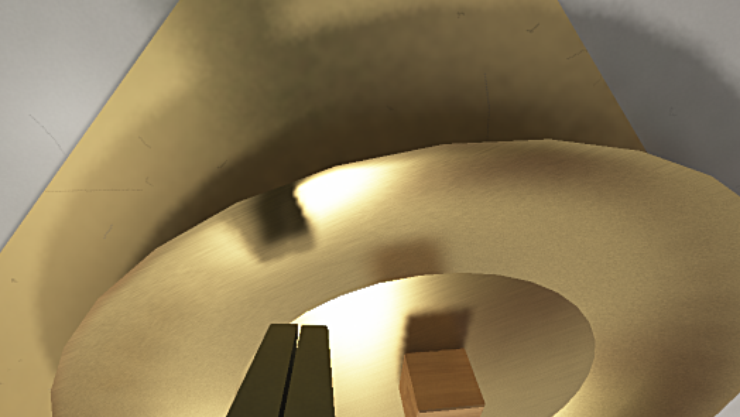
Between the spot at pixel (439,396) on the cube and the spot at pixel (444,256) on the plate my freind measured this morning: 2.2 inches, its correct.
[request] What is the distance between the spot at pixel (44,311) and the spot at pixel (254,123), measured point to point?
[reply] ~3.9 inches
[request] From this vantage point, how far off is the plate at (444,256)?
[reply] ~5.3 inches
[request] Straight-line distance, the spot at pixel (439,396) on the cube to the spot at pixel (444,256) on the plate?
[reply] 2.2 inches
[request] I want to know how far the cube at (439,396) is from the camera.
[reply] ~6 inches
